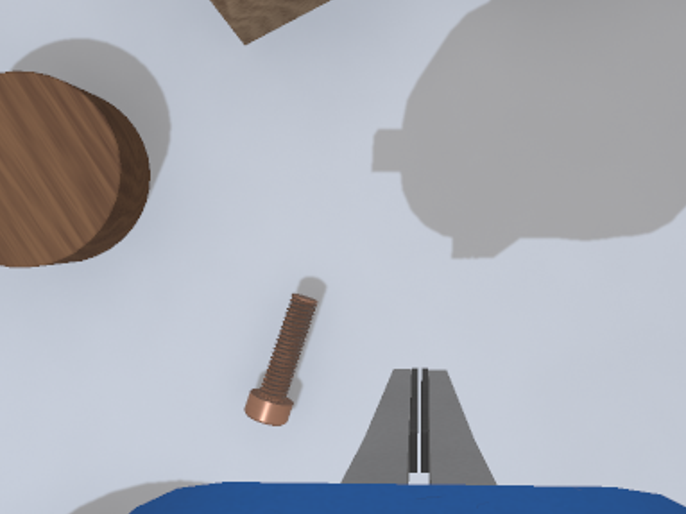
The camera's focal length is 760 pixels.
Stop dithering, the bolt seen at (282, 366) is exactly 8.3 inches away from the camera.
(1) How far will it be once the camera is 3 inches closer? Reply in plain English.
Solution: That would be 5.3 inches.
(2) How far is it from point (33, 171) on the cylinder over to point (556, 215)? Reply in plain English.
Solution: 5.5 inches
